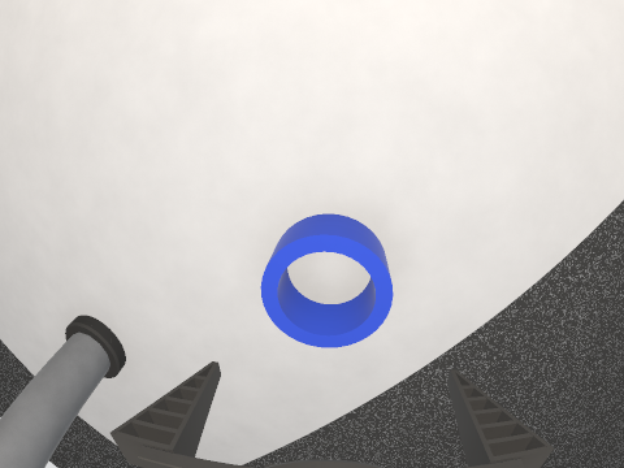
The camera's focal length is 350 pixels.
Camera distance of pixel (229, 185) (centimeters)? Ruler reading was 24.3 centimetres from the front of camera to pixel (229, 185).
24.3 centimeters.
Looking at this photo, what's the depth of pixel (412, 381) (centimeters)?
Approx. 123.2 centimeters.
